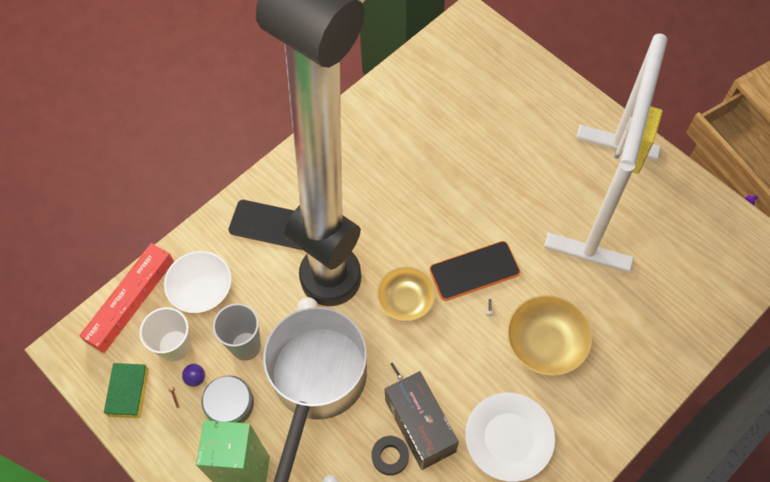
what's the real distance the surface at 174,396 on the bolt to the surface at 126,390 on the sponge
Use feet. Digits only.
0.3

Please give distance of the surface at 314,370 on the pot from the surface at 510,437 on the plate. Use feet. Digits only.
1.2

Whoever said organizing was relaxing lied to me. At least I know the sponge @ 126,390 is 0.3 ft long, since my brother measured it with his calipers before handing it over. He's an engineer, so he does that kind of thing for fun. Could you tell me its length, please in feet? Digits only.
0.3

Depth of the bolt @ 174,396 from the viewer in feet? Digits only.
5.1

